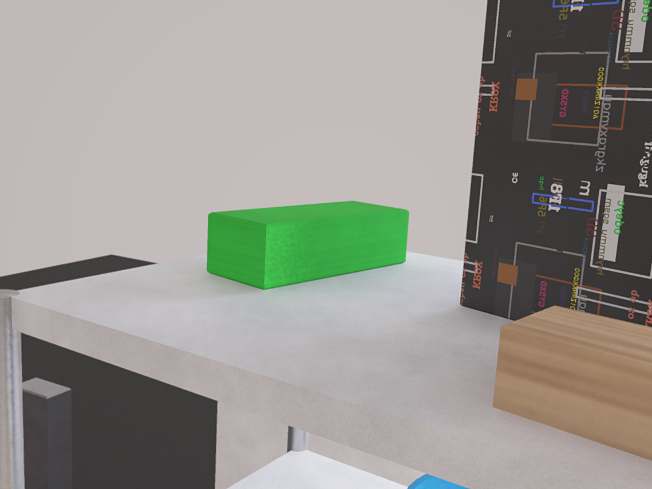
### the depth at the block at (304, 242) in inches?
approx. 14in

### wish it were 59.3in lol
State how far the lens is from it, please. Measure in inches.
approx. 14in

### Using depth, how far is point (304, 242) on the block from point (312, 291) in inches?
approx. 1in

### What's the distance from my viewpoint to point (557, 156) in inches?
approx. 11.5in

